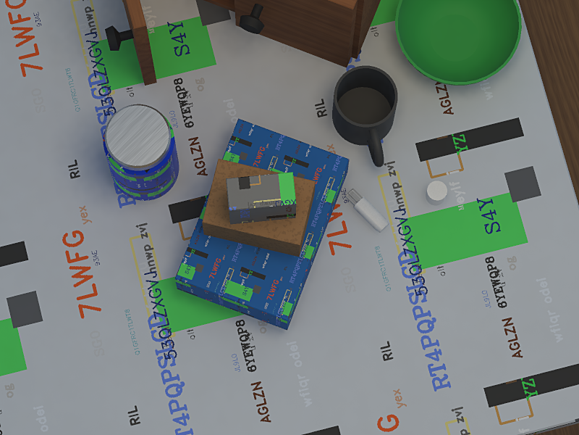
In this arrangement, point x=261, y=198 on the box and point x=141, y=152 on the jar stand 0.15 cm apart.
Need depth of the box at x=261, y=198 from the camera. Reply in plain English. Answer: It's roughly 2.26 m from the lens.
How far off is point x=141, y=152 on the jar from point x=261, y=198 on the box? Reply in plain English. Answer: I think there's been a mix-up: it looks like 0.15 m, not 0.15 cm.
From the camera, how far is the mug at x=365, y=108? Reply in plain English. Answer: Maybe 2.47 m.
